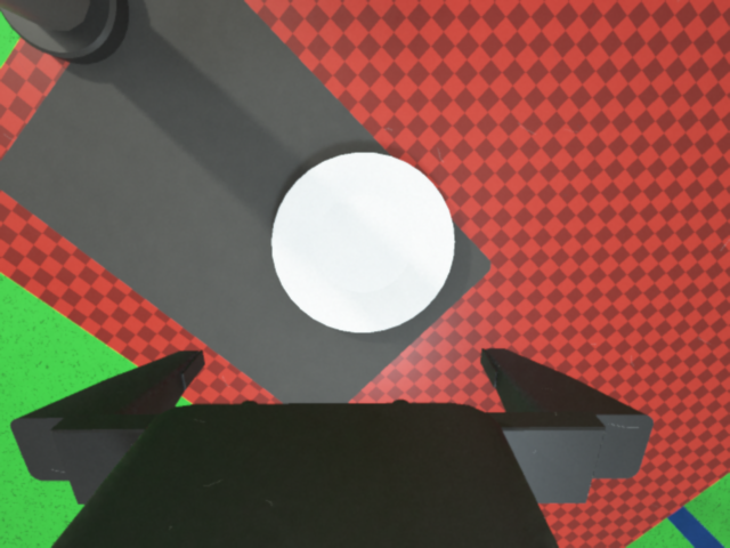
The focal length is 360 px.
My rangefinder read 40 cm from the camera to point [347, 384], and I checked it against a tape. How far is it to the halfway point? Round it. 20 cm
